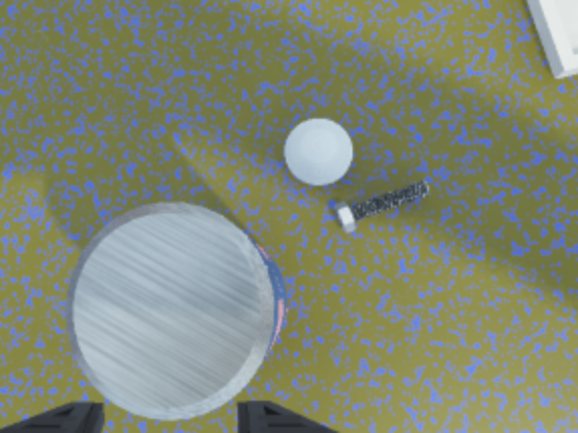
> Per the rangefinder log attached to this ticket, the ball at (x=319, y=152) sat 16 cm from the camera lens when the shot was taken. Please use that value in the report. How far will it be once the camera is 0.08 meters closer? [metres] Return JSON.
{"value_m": 0.08}
